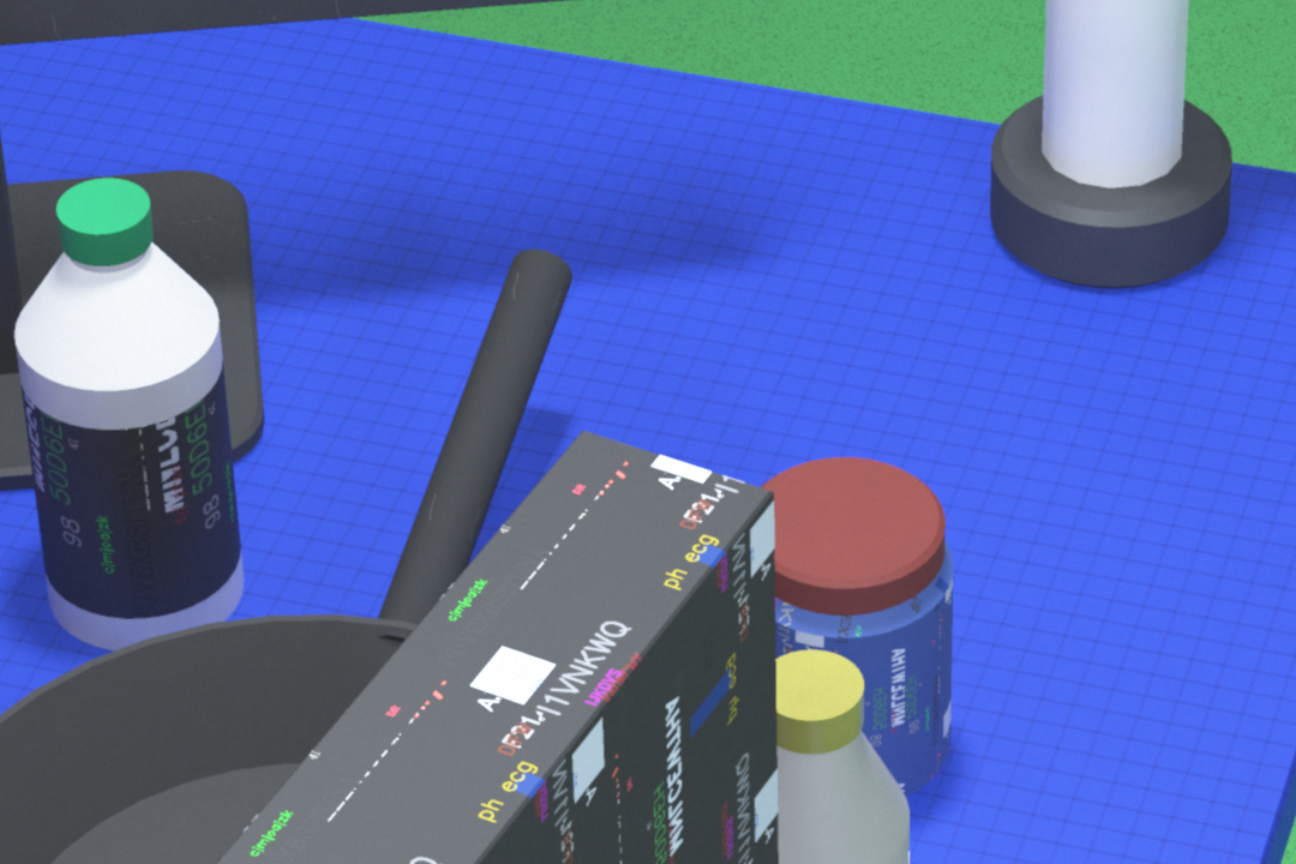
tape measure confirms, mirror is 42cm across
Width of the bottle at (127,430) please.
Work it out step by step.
Distance from the camera: about 172.4 cm
Edges: (26, 424), (225, 400)
Size in the image = sqrt((225 - 26)^2 + (424 - 400)^2) = 200 px
Focal length: about 5260 px
Actual size = distance from the camera * size in the image / focal length = 172.4 * 200 / 5260 = 6.6 cm
